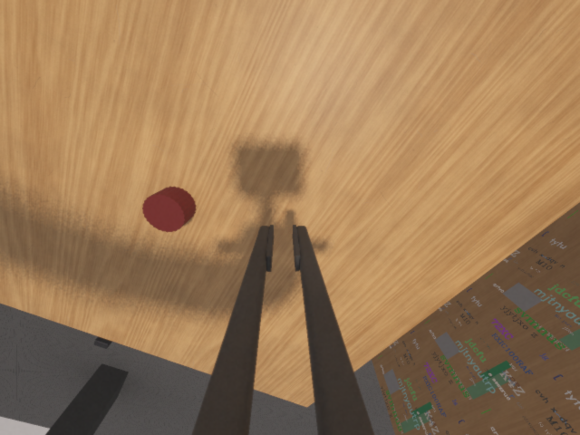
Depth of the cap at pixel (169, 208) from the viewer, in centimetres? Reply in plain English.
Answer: Seen from the camera, the cap at pixel (169, 208) lies at a depth of 16.4cm.
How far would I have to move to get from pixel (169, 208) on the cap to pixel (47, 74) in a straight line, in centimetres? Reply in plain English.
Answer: Going straight from pixel (169, 208) on the cap to pixel (47, 74) covers 12.2cm.
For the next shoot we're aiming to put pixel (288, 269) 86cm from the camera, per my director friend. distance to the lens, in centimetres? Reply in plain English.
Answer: Along the camera's viewing axis, pixel (288, 269) is 21.5cm out.
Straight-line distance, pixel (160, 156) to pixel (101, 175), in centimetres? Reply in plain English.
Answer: Straight-line distance, pixel (160, 156) to pixel (101, 175): 5.8cm.
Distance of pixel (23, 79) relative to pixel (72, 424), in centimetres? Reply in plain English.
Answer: In the real scene, pixel (72, 424) and pixel (23, 79) are separated by 268.5cm, point to point.
